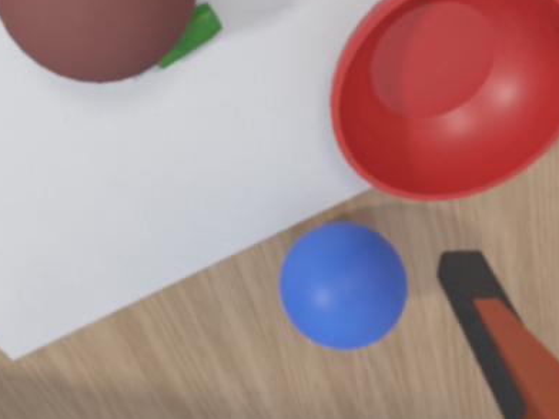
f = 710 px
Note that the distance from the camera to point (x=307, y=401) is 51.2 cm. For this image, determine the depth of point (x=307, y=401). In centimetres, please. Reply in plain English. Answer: It's 51.2 cm, as stated.
